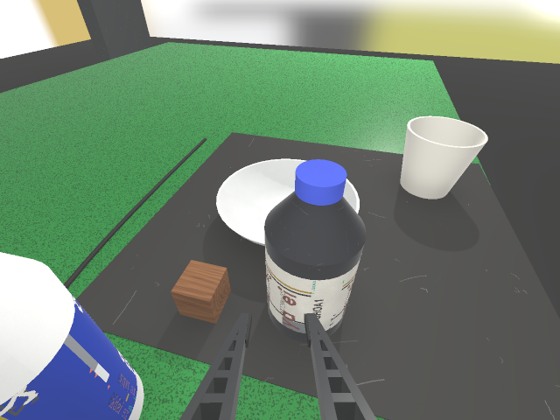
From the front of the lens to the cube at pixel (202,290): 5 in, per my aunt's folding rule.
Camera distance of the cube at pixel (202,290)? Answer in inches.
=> 5 in
